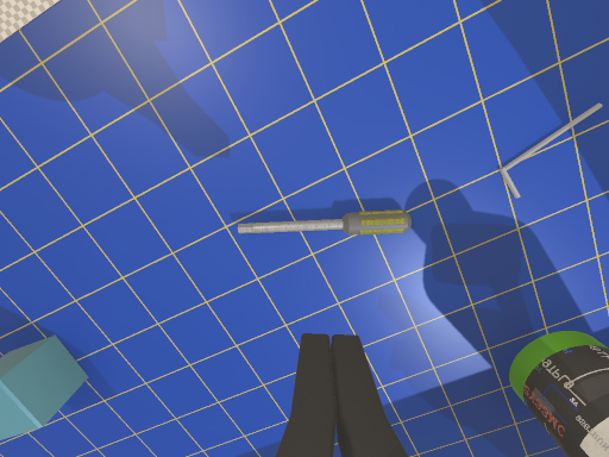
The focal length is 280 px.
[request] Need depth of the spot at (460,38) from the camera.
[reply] 14.8 centimetres
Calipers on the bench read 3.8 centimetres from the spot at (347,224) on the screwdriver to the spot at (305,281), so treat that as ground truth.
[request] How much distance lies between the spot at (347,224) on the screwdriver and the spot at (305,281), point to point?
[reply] 3.8 centimetres
